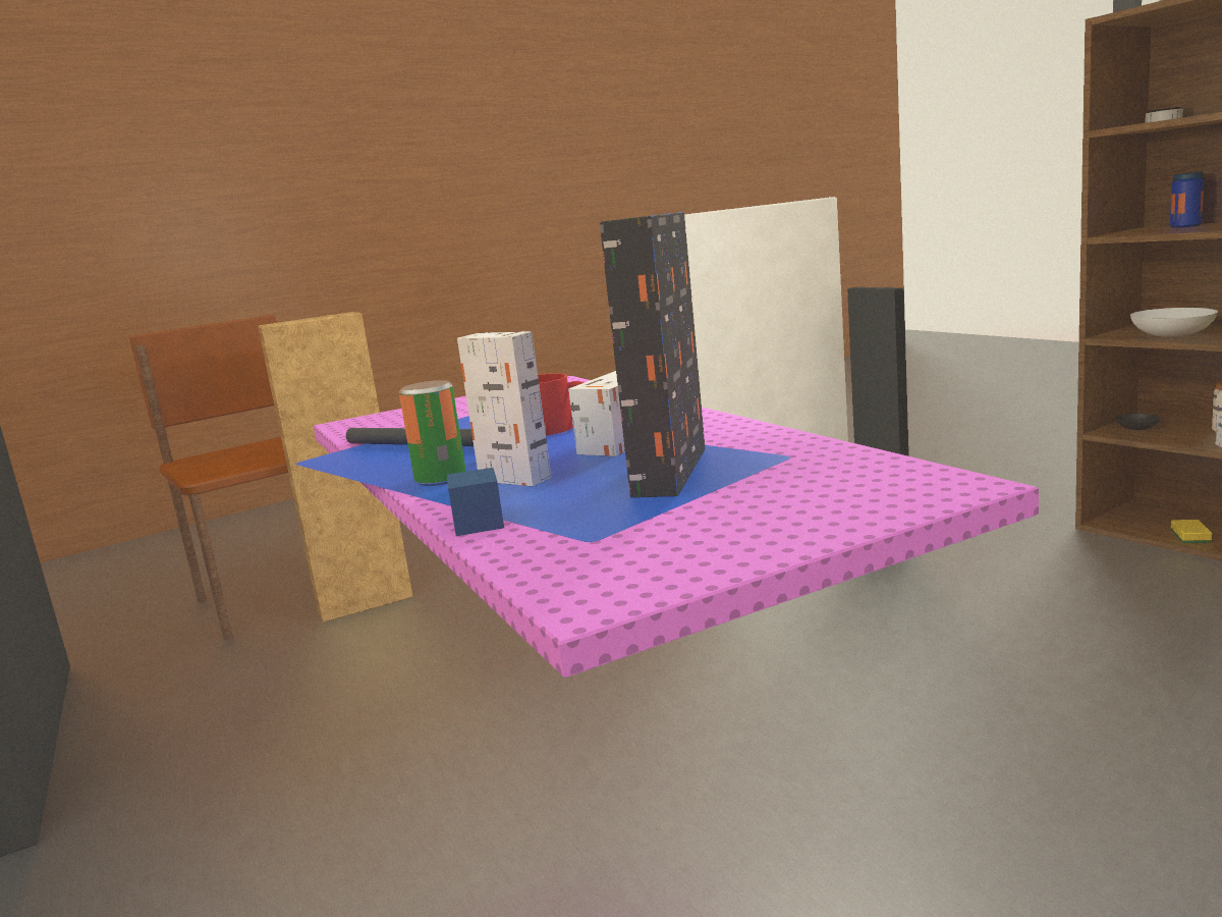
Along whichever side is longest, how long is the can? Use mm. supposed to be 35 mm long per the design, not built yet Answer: Roughly 127 mm at its longest.
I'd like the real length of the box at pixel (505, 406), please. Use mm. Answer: Around 183 mm, longest side.
